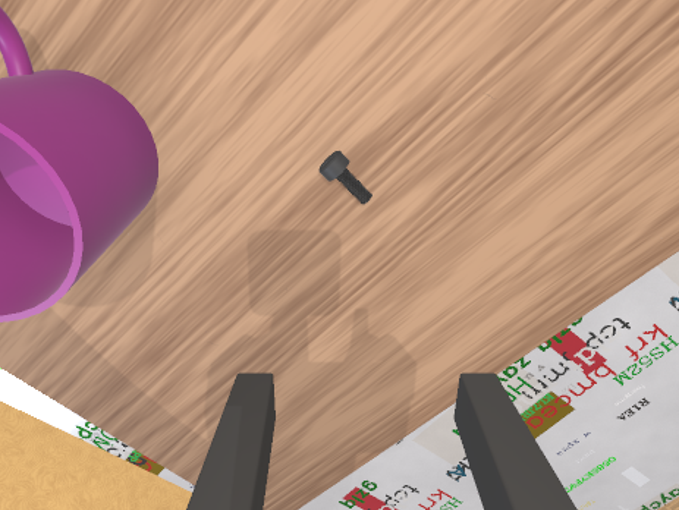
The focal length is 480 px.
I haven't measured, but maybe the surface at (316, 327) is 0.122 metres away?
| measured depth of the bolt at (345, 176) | 0.248 metres |
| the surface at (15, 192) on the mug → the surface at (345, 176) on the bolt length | 0.176 metres |
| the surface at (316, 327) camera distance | 0.302 metres |
